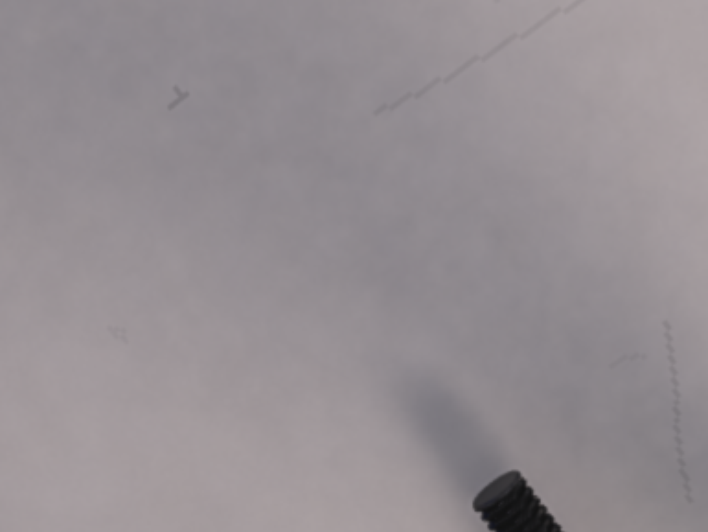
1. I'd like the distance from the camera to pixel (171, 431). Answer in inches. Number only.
4.5
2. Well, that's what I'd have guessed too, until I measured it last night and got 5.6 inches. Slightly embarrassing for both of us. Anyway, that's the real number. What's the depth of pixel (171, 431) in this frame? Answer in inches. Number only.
5.6
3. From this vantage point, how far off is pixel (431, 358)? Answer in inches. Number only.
5.3
